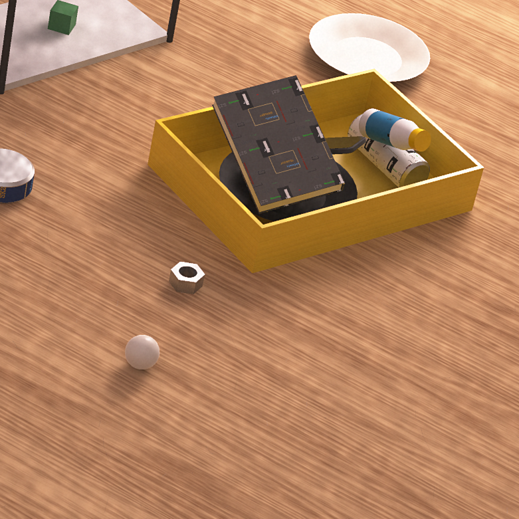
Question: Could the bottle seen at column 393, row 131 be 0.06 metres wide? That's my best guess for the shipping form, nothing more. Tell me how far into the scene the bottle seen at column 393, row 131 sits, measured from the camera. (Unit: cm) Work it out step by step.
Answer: Actual span: about 4.2 cm
Endpoints: (390, 146), (399, 117)
Span in the image = sqrt((399 - 390)^2 + (146 - 117)^2) = 30 px
Focal length: about 2450 px
Distance = focal length * actual span / span in the image = 2450 * 4.2 / 30 = 343.0 cm
